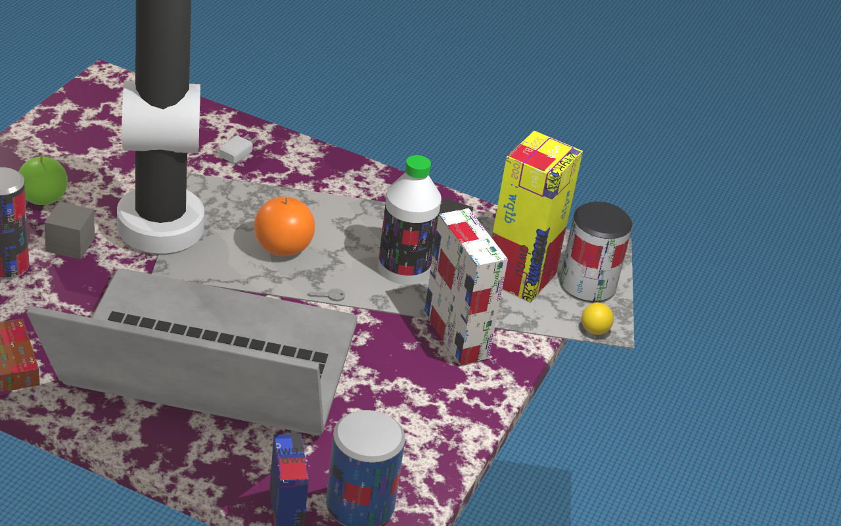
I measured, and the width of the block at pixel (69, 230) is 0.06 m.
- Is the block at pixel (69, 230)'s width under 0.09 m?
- Yes.
